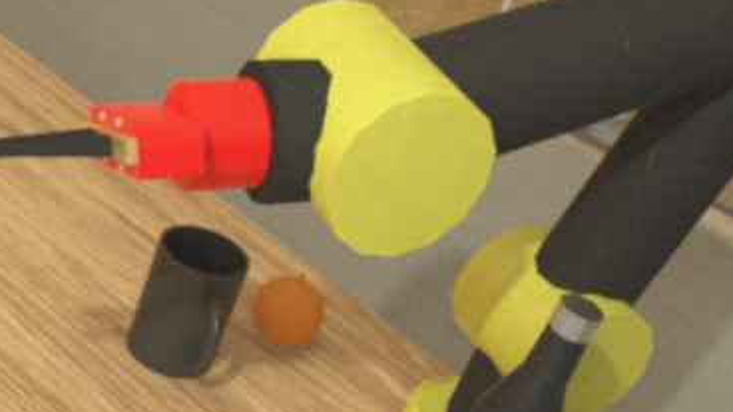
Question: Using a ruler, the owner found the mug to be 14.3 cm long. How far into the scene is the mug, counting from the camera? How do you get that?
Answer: True size ≈ 14.3 cm (your figure)
Edges: (163, 375), (211, 231)
Size in the image = √((211 − 163)² + (375 − 231)²) = 152 px
Focal length ≈ 1300 px
Distance from the camera = focal length × true size ÷ size in the image = 1300 × 14.3 ÷ 152 = 122.3 cm
